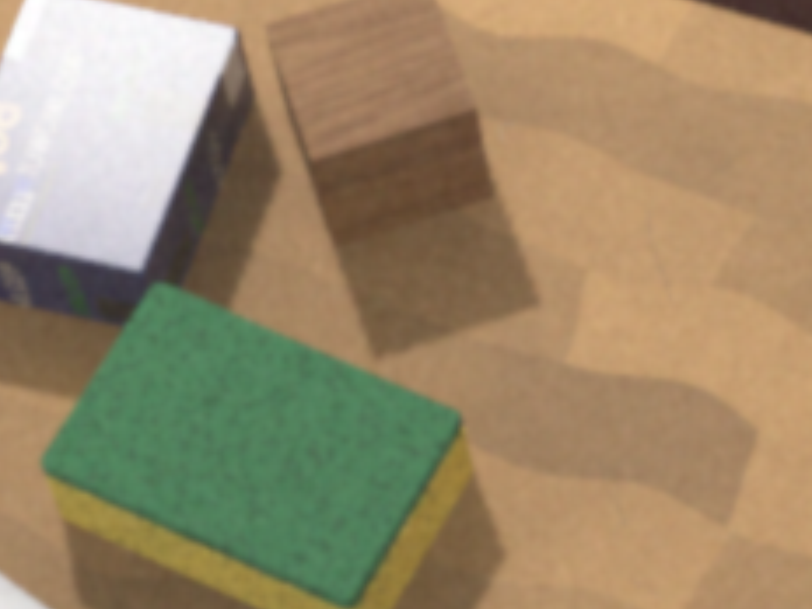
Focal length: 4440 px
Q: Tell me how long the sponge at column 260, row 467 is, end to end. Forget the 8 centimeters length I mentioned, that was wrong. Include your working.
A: Distance from the camera ≈ 120.3 cm
Endpoints: (89, 386), (429, 541)
Apparent size = √((429 − 89)² + (541 − 386)²) = 374 px
Physical size = distance from the camera × apparent size / focal length = 120.3 × 374 / 4440 = 10.1 cm
